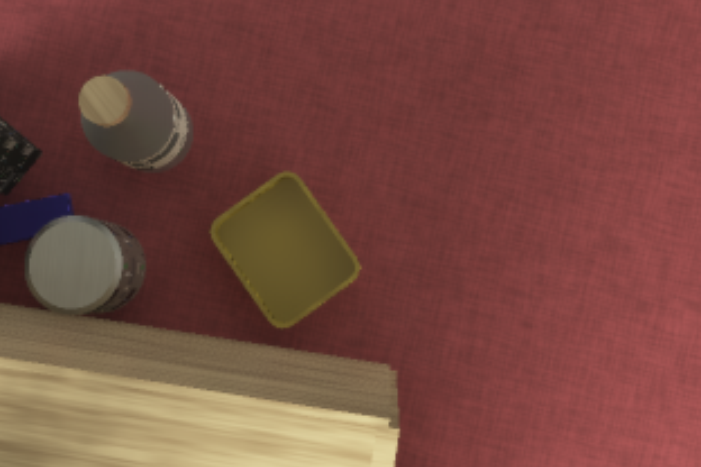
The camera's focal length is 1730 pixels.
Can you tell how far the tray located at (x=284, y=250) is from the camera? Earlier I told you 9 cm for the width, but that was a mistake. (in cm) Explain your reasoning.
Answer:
Physical size ~ 7.9 cm
Endpoints: (241, 281), (329, 219)
Size in the image = sqrt((329 - 241)**2 + (281 - 219)**2) = 108 px
Distance from the camera = focal length * physical size / size in the image = 1730 * 7.9 / 108 = 126.5 cm
